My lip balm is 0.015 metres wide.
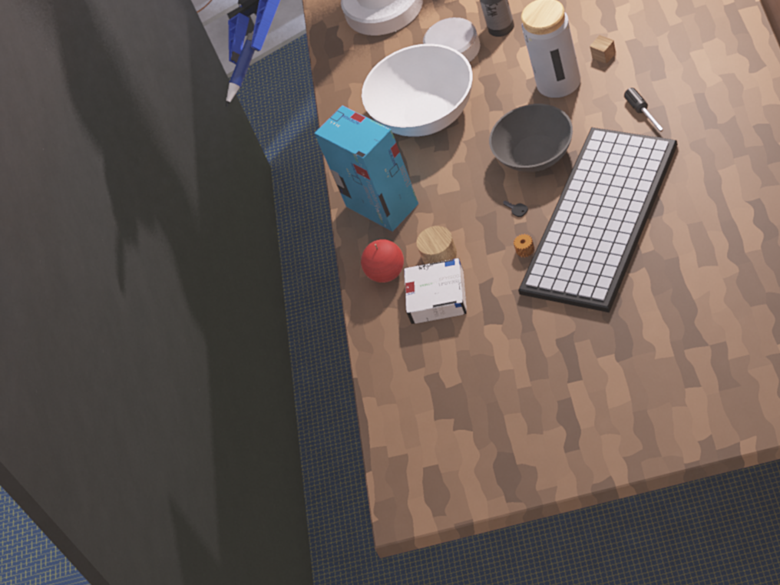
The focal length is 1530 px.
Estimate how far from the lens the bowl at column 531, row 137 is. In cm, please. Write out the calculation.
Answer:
Physical span ≈ 11.9 cm
Edge pixels: (489, 137), (571, 137)
Span in the image = 571 - 489 = 82 px
Depth = focal length * physical span / span in the image = 1530 * 11.9 / 82 = 222.0 cm
